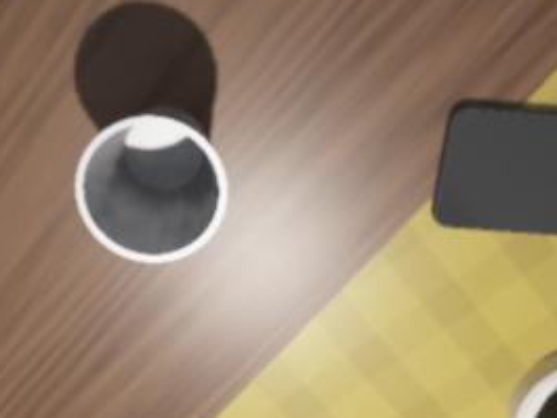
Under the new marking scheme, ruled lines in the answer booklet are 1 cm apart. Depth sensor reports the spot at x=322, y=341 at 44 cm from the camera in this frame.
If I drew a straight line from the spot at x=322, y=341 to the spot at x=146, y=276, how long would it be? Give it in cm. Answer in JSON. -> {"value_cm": 10.6}
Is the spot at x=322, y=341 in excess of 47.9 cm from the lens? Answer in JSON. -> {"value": false}
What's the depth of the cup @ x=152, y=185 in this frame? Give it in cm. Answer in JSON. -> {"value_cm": 40.2}
